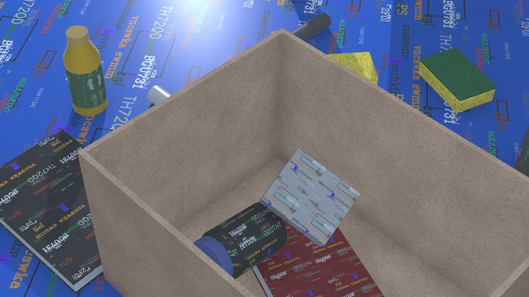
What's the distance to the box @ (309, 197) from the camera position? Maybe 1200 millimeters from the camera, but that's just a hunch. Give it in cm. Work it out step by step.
Physical size ≈ 9.0 cm
Edge pixels: (278, 174), (341, 220)
Apparent size = √((341 − 278)² + (220 − 174)²) = 78 px
Focal length ≈ 800 px
Distance = focal length × physical size / apparent size = 800 × 9.0 / 78 = 92.3 cm
